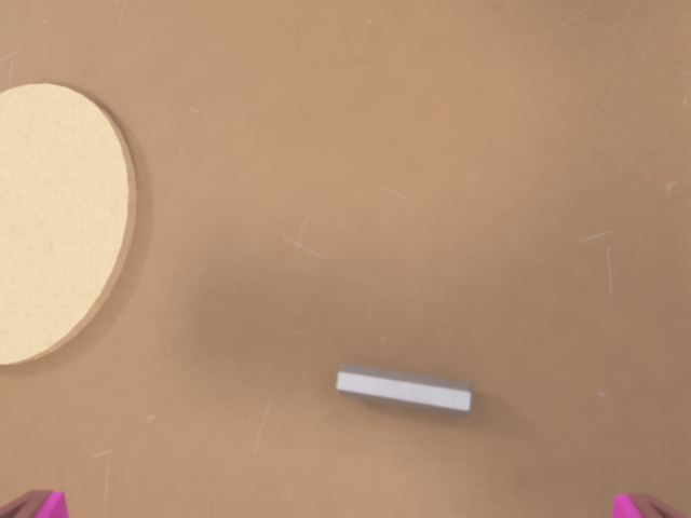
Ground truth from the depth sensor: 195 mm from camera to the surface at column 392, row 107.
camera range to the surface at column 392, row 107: 195 mm
